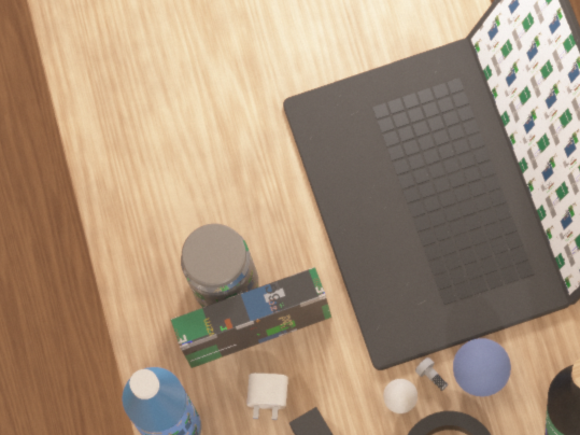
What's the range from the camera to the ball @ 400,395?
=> 2.48 m
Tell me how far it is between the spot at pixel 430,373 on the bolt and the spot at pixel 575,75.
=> 0.38 m
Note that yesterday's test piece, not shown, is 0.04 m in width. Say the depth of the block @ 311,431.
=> 2.48 m
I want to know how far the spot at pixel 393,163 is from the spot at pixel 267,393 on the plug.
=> 0.32 m
